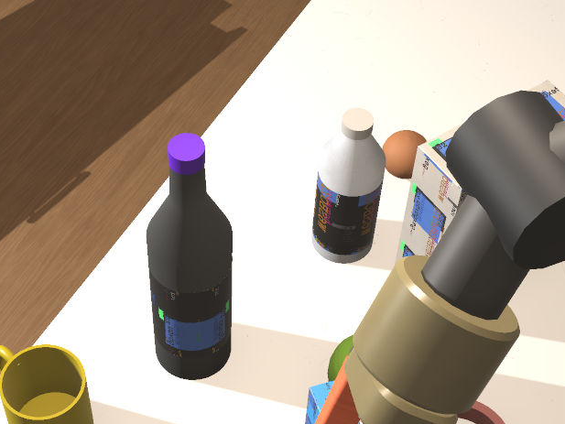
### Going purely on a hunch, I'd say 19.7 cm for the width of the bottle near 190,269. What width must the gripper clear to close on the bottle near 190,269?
about 7.4 cm

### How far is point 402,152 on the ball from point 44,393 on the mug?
about 45.9 cm

